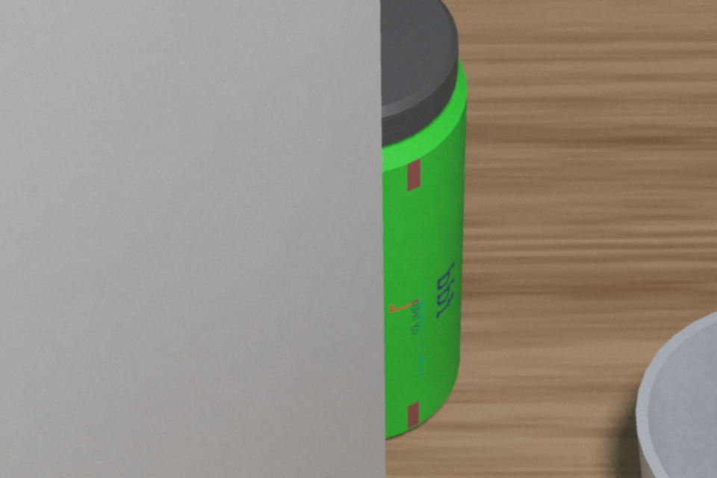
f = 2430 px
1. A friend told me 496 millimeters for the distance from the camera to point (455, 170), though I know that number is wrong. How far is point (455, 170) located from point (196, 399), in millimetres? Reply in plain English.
That's roughly 123 millimeters.
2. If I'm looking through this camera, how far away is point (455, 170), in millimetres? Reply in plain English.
Roughly 667 millimeters from the viewpoint.
